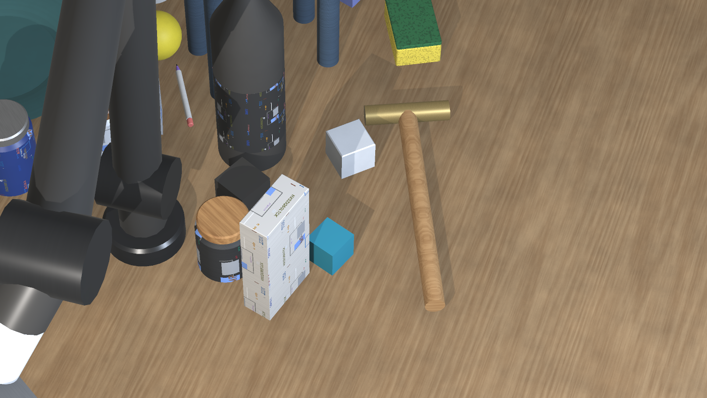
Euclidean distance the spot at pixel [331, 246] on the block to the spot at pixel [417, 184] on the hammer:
0.15 m
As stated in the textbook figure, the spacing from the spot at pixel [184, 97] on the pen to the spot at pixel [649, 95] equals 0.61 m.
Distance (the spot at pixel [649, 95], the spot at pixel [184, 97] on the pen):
0.61 m
